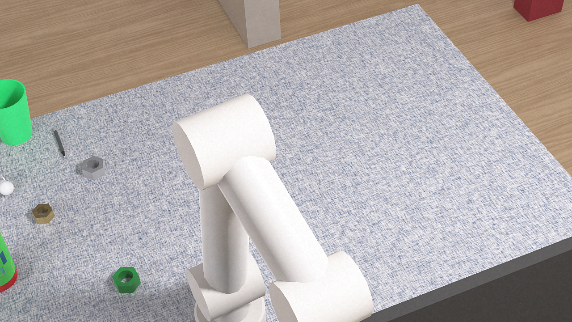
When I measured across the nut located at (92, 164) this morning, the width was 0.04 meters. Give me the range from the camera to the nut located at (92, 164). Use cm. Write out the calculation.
Physical size = 4.0 cm (from the question)
Edges: (82, 171), (104, 164)
Size in pixels = √((104 − 82)² + (171 − 164)²) = 23 px
Focal length ≈ 880 px
Depth = focal length × physical size ÷ size in pixels = 880 × 4.0 ÷ 23 = 153.0 cm
